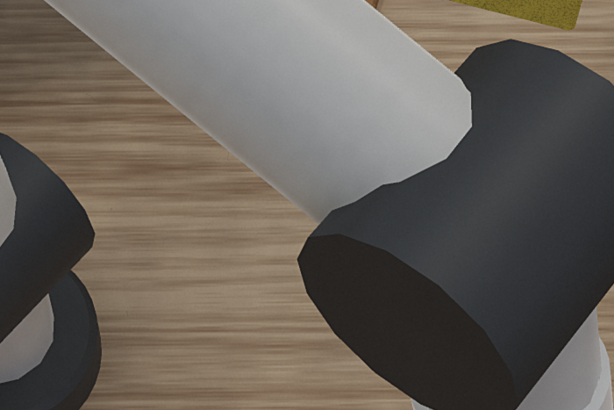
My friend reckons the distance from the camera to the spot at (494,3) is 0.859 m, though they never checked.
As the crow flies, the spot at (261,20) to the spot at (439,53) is 0.567 m.
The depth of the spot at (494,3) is 0.941 m.
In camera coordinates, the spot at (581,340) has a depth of 0.581 m.
